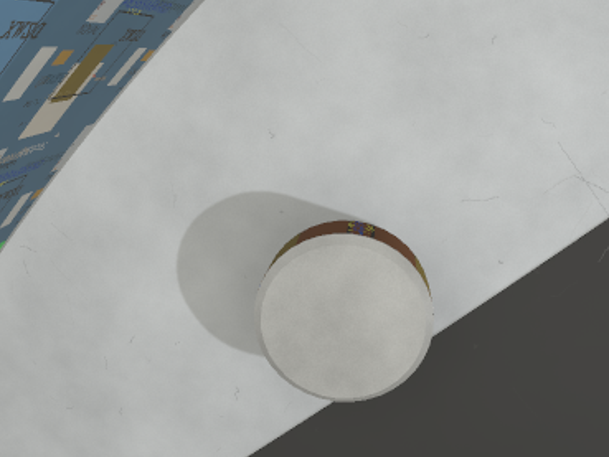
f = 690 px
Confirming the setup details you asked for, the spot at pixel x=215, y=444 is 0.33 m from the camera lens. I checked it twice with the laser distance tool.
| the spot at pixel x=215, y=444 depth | 0.33 m |
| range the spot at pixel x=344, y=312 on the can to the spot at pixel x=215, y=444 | 0.111 m |
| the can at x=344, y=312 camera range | 0.273 m |
